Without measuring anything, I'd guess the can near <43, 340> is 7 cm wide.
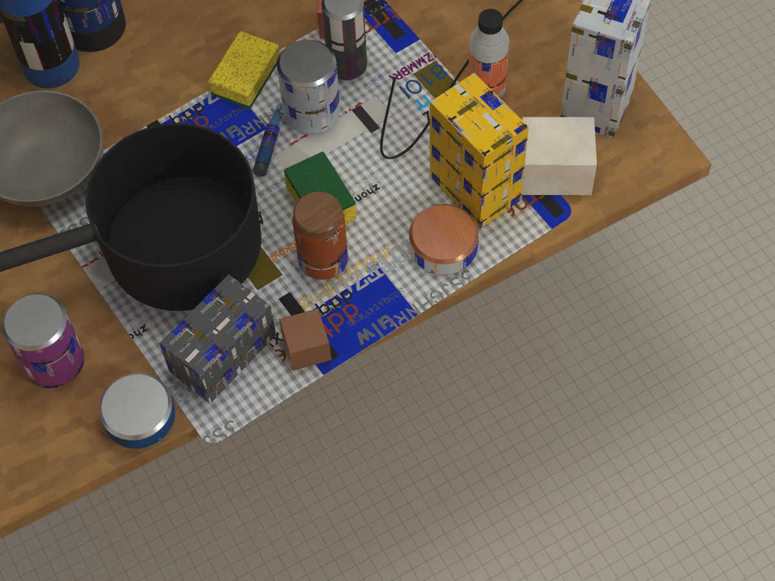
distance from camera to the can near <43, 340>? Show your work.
Actual size ≈ 7.3 cm
Edges: (14, 355), (72, 326)
Apparent size = √((72 − 14)² + (355 − 326)²) = 65 px
Focal length ≈ 1530 px
Depth = focal length × actual size / apparent size = 1530 × 7.3 / 65 = 171.8 cm
